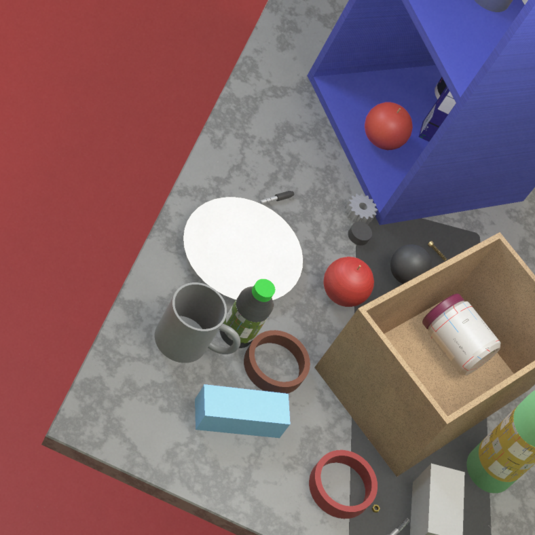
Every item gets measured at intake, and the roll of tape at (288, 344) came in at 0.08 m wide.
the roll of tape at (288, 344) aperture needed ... 0.08 m.
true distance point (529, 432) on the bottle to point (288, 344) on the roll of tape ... 0.31 m.
